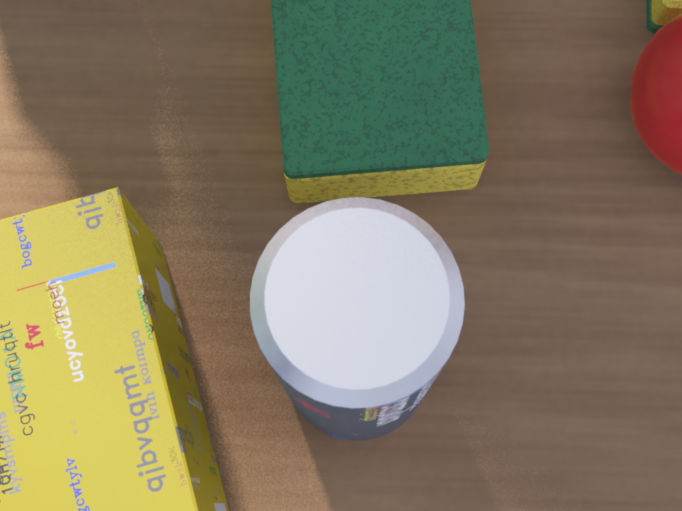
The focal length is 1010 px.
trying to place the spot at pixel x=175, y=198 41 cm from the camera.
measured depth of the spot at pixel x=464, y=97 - 36 cm
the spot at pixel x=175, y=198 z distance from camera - 39 cm
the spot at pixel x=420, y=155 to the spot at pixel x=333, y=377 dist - 14 cm
